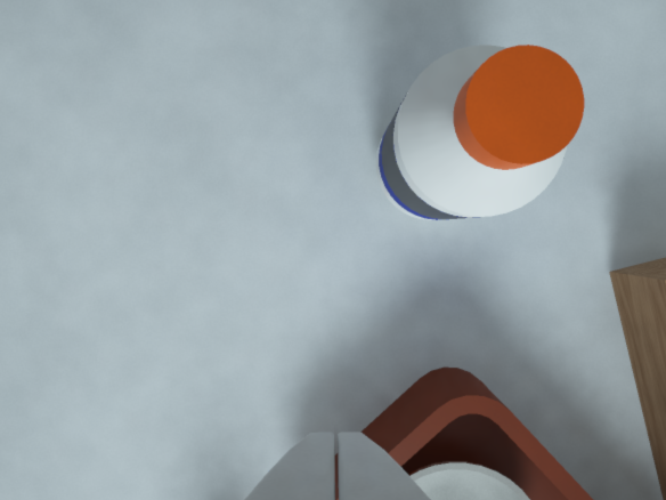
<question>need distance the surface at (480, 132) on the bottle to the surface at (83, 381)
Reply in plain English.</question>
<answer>~22.3 centimeters</answer>
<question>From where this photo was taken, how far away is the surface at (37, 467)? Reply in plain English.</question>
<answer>Close to 24.9 centimeters.</answer>
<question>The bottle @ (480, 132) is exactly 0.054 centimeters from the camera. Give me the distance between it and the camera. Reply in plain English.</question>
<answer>About 12.9 centimeters, going by the photo. Is 0.054 centimeters a typo?</answer>
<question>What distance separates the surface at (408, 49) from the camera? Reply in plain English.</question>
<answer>The camera is 24.1 centimeters from the surface at (408, 49).</answer>
